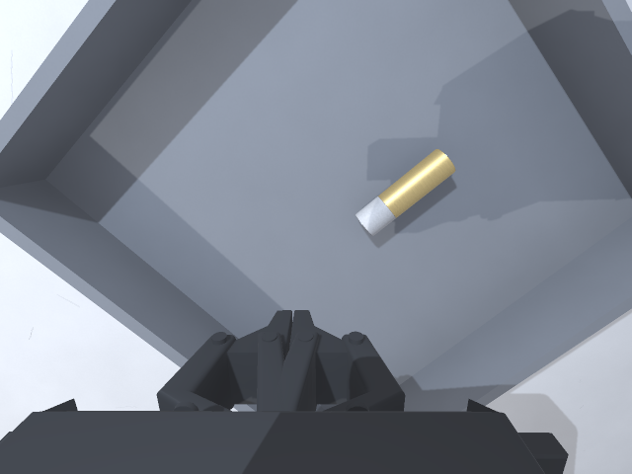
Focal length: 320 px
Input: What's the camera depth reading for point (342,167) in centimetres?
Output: About 16.1 cm.
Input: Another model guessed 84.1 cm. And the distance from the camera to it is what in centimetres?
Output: About 16.1 cm.
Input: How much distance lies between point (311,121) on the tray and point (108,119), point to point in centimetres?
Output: About 9.6 cm.
